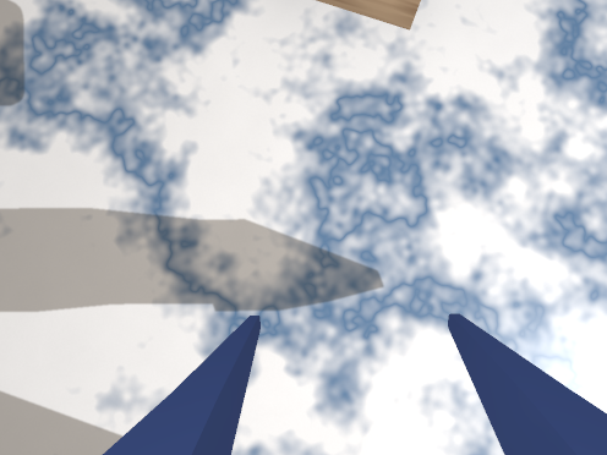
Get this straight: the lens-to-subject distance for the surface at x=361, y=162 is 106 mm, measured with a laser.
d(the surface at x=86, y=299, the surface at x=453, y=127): 144 mm
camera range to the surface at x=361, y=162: 106 mm
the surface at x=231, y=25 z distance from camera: 114 mm
